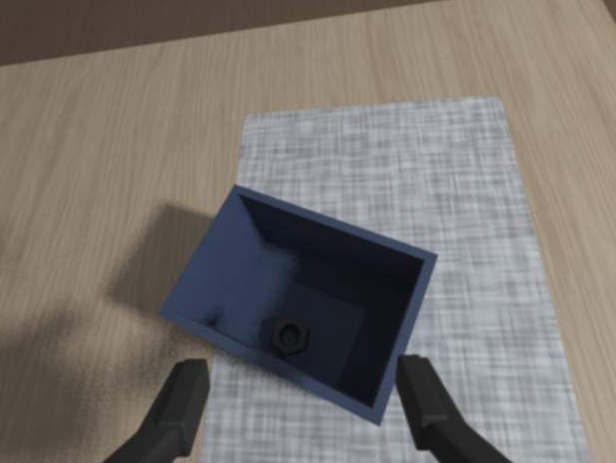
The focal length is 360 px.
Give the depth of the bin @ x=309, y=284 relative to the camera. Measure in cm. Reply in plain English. The bin @ x=309, y=284 is at a depth of 23.2 centimetres.
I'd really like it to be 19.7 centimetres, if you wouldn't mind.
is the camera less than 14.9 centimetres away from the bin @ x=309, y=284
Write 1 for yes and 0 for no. 0
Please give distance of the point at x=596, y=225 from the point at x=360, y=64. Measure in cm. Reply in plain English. Taking depth into account, the point at x=596, y=225 and the point at x=360, y=64 are 21.1 centimetres apart.
